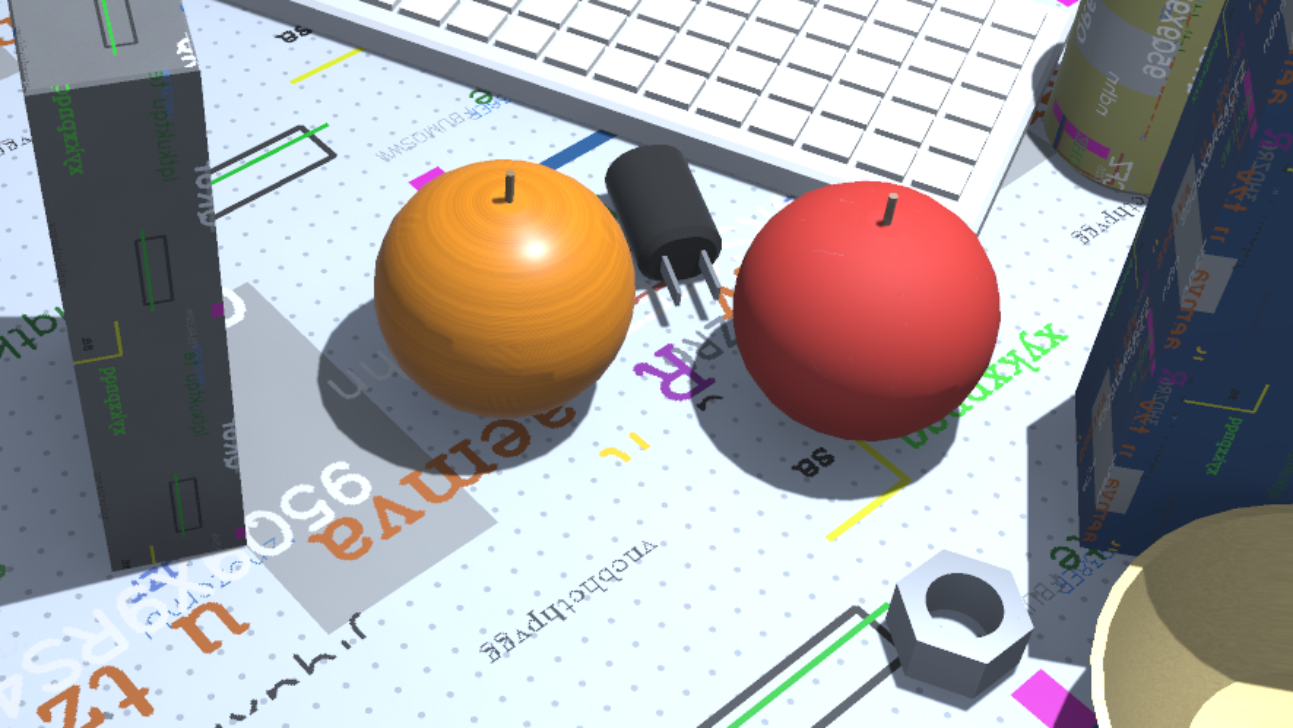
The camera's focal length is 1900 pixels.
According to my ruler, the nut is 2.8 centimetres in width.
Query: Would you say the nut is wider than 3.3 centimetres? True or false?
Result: False
